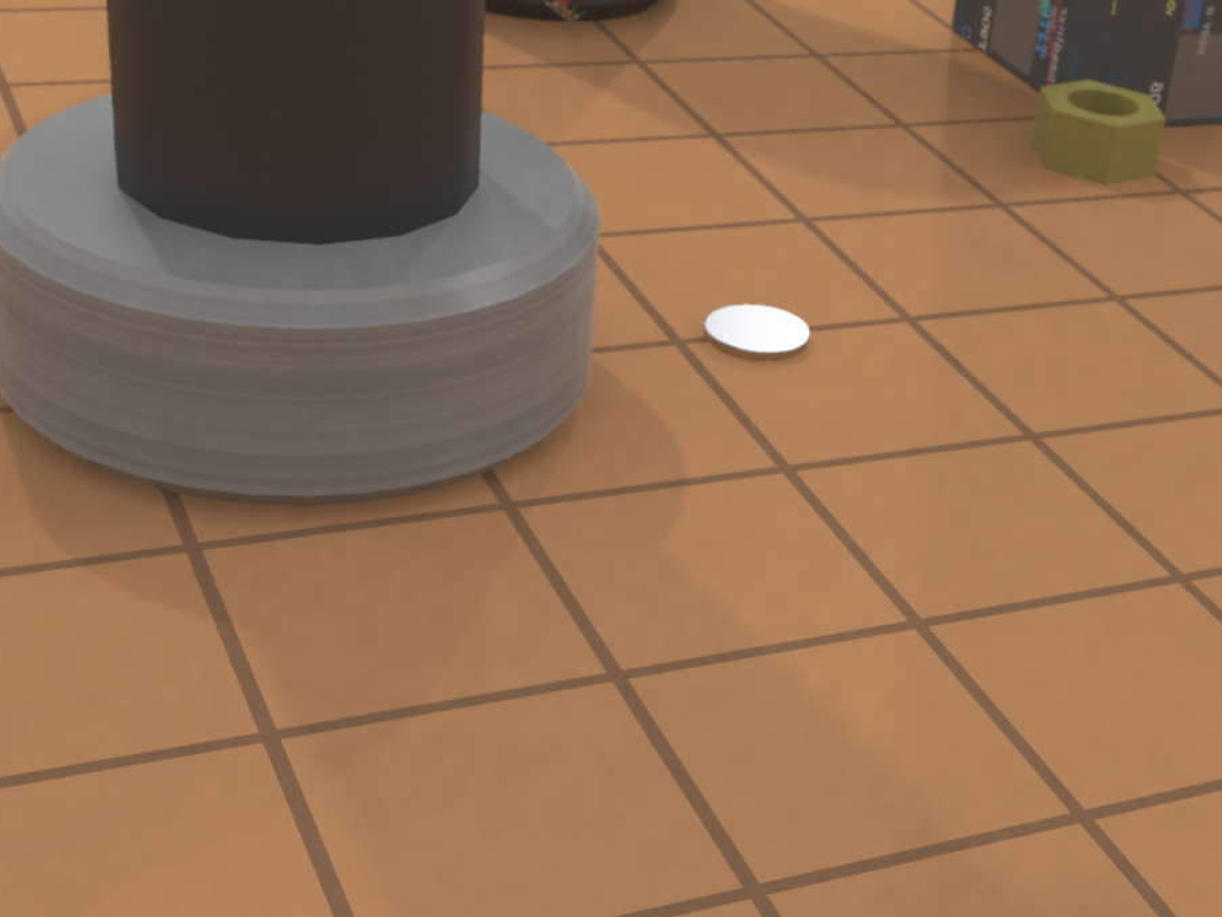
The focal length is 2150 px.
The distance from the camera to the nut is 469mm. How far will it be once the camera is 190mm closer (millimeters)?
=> 279mm
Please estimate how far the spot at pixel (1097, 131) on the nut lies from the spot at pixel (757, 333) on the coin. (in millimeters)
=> 122mm
